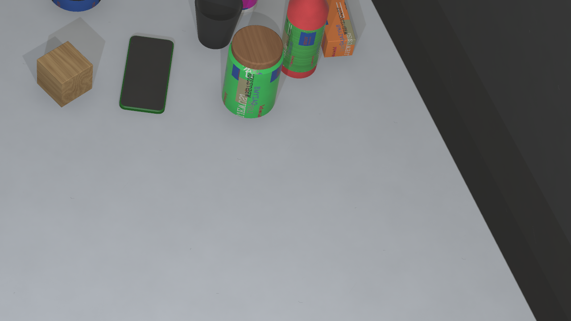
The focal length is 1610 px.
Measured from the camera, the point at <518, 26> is 2.55 metres away.
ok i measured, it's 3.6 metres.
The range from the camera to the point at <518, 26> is 3.6 metres.
